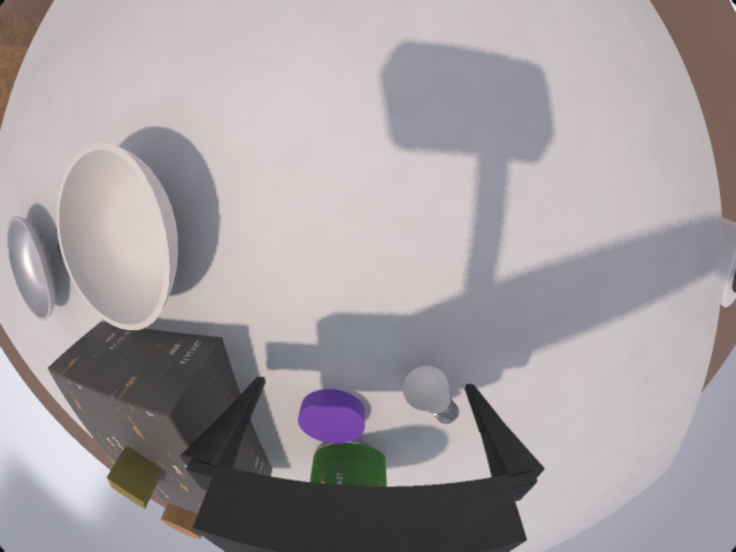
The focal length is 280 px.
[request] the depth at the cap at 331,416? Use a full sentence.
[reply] The camera is separated from the cap at 331,416 by 14.7 cm.
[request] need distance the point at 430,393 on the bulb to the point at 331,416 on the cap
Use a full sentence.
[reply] Taking depth into account, the point at 430,393 on the bulb and the point at 331,416 on the cap are 6 cm apart.
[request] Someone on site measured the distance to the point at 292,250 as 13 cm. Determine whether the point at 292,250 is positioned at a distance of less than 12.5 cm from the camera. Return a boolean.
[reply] False
